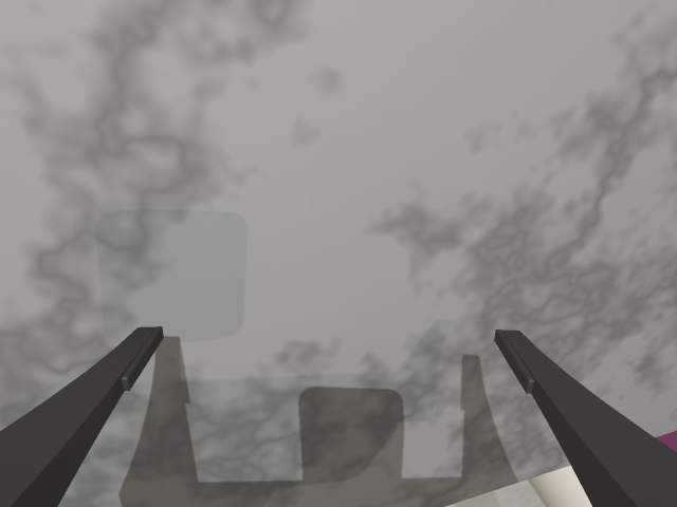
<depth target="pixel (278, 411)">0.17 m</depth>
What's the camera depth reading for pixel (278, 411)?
0.17 m

